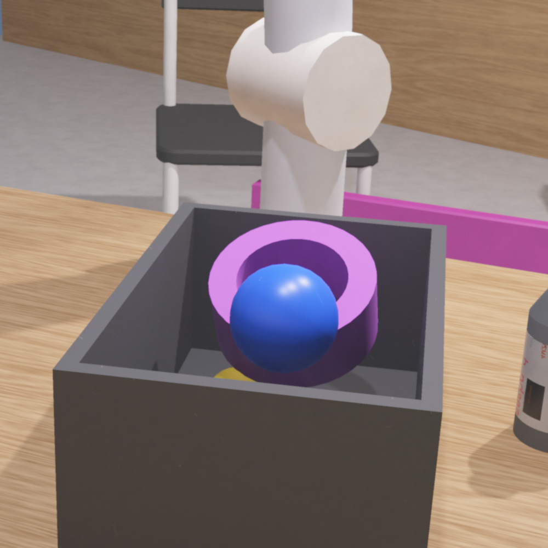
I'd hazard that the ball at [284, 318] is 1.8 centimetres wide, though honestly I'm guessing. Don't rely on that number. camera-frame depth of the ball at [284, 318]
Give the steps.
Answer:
True size ≈ 6.5 cm
Opposite edges: (229, 318), (338, 318)
Size in pixels = 338 - 229 = 109 px
Focal length ≈ 1110 px
Distance = focal length * true size / size in pixels = 1110 * 6.5 / 109 = 66.2 cm
